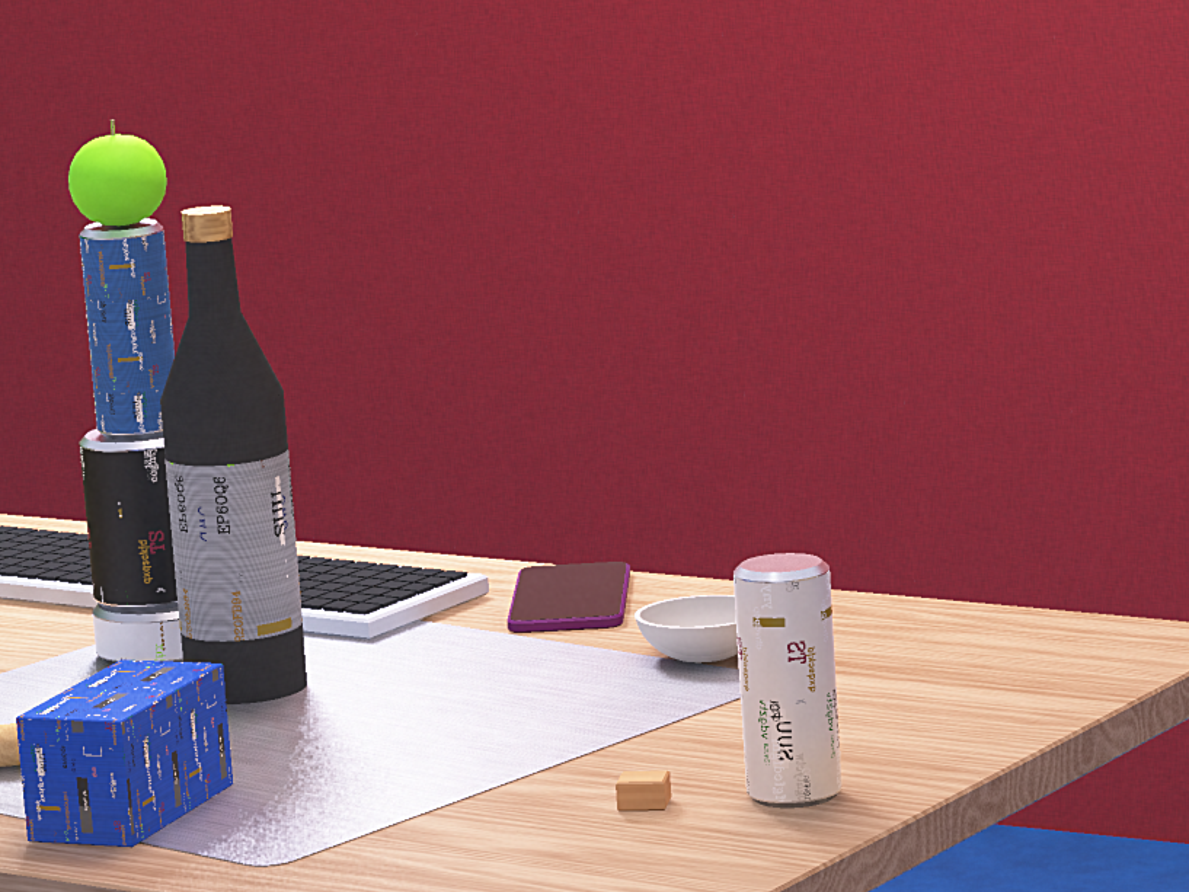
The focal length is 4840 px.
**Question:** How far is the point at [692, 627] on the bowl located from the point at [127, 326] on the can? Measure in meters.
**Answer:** 0.41

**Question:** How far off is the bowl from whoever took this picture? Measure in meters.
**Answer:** 2.97

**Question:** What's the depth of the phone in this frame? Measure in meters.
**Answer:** 3.16

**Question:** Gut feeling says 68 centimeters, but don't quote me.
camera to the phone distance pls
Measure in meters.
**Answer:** 3.16

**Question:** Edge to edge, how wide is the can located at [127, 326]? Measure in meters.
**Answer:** 0.05

